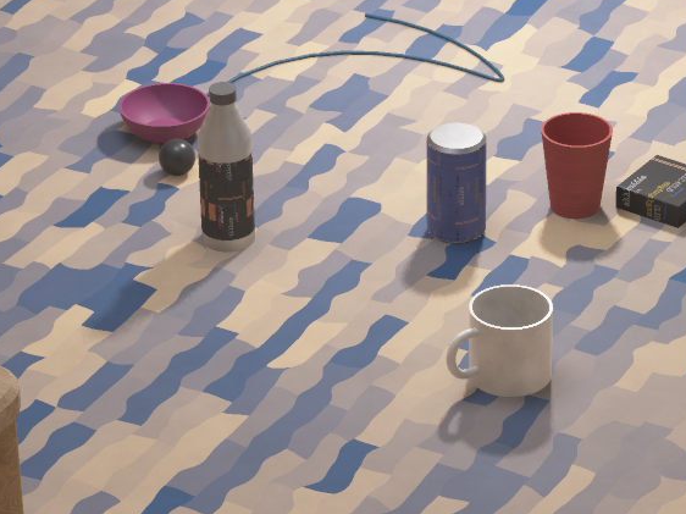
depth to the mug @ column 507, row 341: 339 centimeters.
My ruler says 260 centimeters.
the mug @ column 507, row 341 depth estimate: 260 centimeters.
